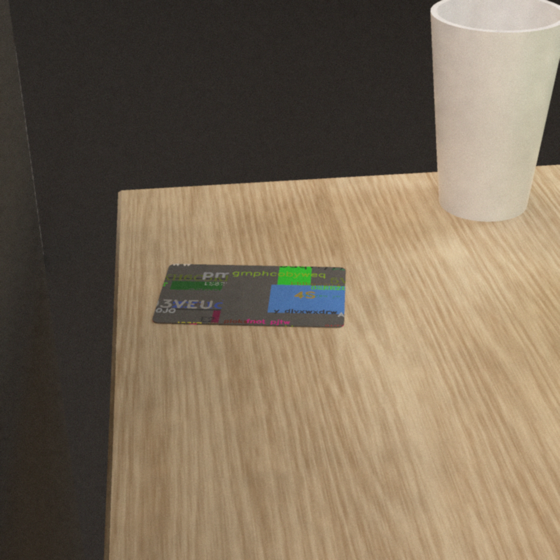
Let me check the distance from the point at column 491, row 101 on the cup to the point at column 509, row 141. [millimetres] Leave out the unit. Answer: 25
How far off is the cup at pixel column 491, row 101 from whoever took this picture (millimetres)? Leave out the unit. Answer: 537
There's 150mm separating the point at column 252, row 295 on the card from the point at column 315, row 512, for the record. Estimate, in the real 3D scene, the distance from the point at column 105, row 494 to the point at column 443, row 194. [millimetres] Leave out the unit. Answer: 1042
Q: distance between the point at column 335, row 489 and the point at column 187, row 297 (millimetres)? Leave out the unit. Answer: 149
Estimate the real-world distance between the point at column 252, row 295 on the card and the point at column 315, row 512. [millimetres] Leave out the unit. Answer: 150
